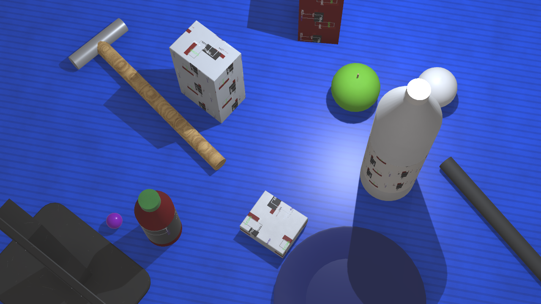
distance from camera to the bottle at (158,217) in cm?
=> 110 centimetres.
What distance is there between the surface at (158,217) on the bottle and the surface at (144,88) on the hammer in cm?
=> 27 centimetres.
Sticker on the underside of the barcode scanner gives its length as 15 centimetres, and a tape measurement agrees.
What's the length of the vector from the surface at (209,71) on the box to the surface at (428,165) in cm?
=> 39 centimetres.
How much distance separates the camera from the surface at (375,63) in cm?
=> 132 centimetres.
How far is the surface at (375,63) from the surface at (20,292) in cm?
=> 69 centimetres.
